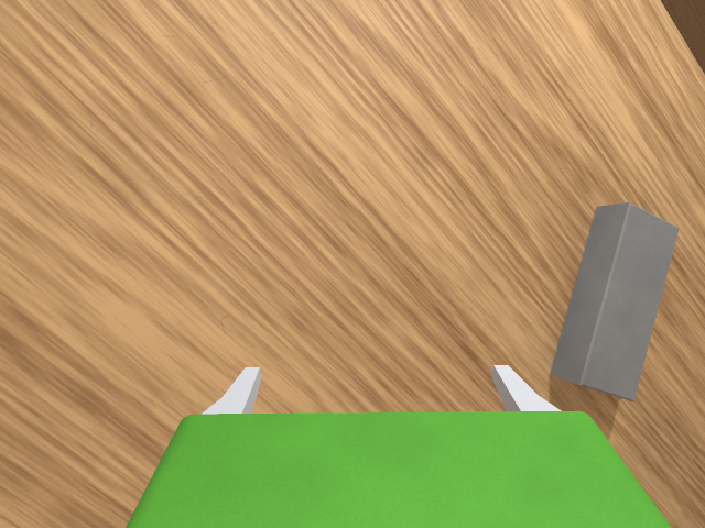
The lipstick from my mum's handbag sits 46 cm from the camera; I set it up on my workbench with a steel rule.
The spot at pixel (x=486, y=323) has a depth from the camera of 26.4 cm.
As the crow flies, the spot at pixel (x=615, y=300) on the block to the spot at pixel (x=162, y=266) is 27.1 cm.
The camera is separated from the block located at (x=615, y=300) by 26.1 cm.
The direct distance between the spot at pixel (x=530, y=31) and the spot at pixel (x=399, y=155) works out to 13 cm.
